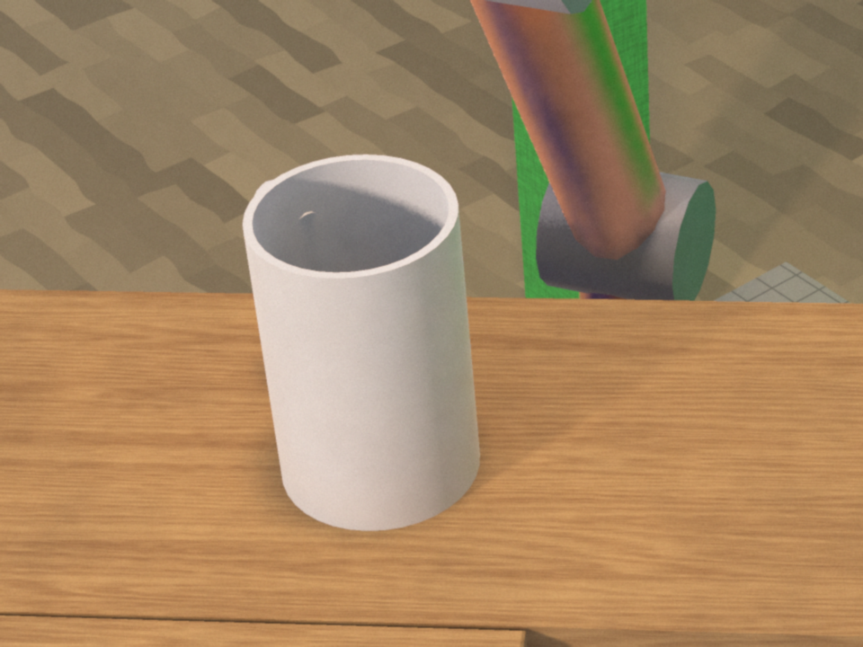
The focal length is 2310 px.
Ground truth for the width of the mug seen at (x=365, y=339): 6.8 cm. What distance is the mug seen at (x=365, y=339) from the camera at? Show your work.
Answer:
Real size ~ 6.8 cm, as given
Edge pixels: (263, 357), (469, 328)
Apparent size = sqrt((469 - 263)**2 + (357 - 328)**2) = 208 px
Depth = focal length * real size / apparent size = 2310 * 6.8 / 208 = 75.5 cm
